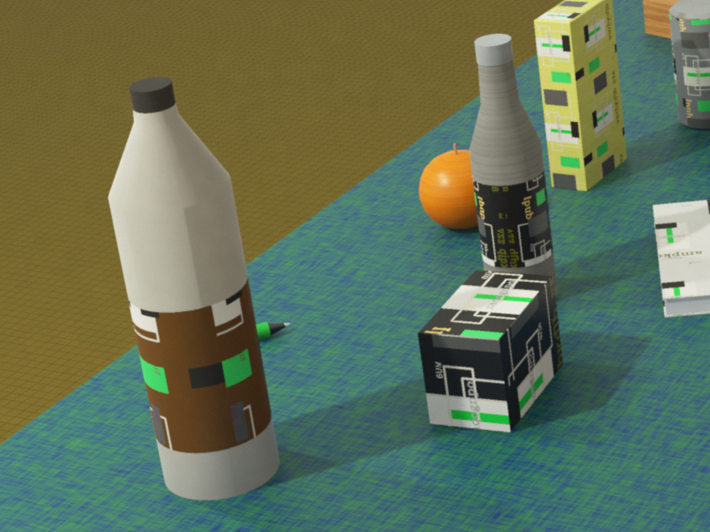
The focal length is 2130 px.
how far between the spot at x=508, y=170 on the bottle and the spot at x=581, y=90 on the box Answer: 0.26 m
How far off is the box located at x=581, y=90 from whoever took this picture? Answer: 1.98 m
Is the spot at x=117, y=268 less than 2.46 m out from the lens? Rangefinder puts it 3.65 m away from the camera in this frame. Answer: no
